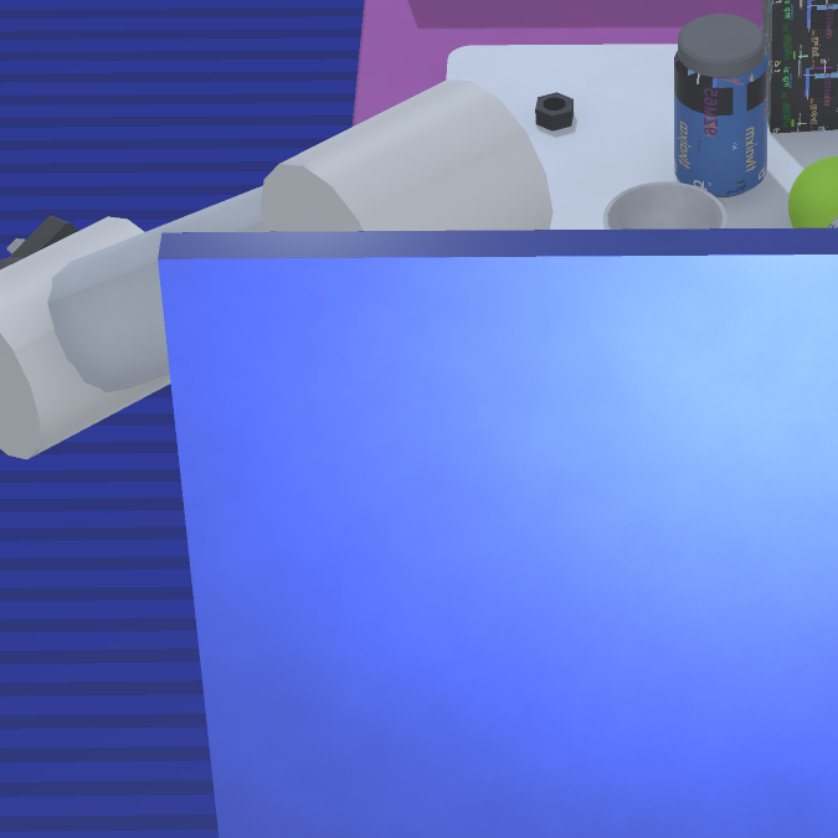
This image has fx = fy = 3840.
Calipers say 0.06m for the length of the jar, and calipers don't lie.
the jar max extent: 0.06m
